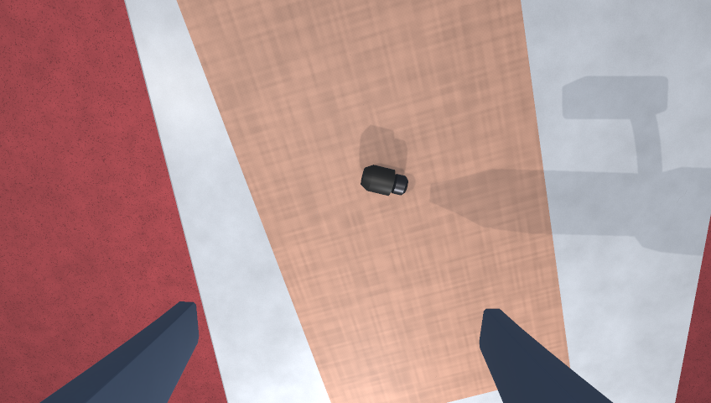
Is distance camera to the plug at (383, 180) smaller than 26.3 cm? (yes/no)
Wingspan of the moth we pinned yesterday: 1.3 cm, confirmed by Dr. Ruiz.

no

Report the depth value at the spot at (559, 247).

approximately 36.9 cm

